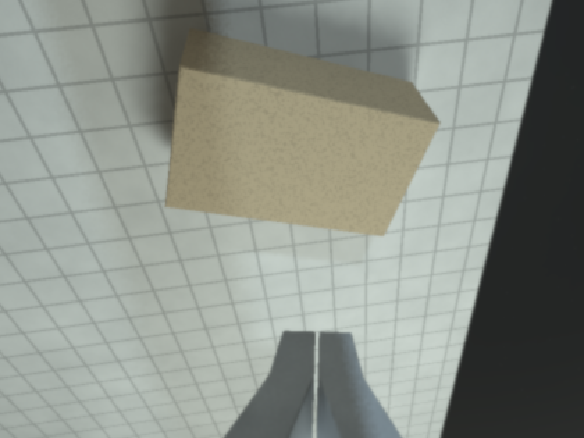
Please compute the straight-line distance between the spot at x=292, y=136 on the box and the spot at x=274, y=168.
0.9 inches

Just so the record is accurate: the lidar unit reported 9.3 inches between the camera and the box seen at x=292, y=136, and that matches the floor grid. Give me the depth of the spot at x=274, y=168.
9.8 inches

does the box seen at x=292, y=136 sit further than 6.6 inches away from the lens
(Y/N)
Y

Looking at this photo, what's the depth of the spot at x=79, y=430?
20.5 inches

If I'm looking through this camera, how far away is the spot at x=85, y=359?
17.2 inches

